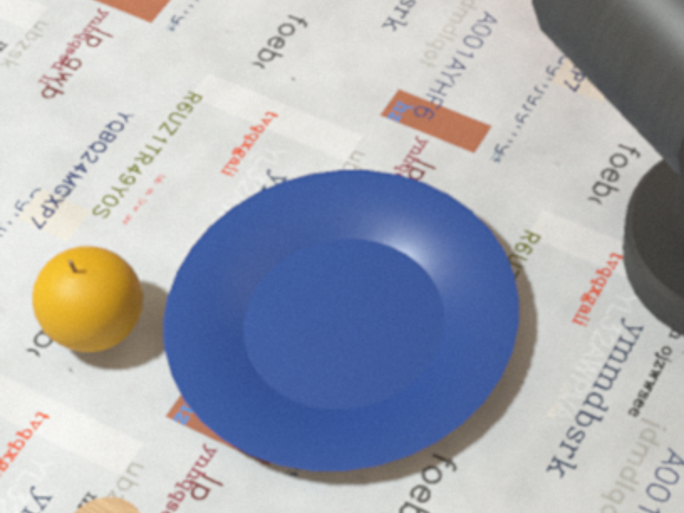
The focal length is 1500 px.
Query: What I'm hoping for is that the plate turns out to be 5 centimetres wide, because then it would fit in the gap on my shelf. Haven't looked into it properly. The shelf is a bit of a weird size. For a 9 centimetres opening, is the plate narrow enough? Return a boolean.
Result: false
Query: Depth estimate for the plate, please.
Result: 88 centimetres
